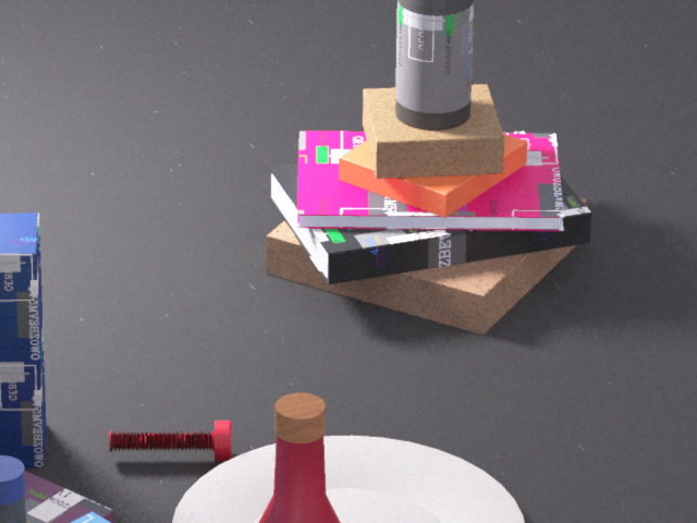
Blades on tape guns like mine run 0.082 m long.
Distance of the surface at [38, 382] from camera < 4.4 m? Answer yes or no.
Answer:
Yes
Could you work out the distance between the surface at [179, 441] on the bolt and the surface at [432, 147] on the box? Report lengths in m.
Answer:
0.34 m
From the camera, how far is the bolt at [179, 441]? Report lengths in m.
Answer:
2.77 m
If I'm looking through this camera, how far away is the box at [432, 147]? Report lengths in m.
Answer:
2.96 m
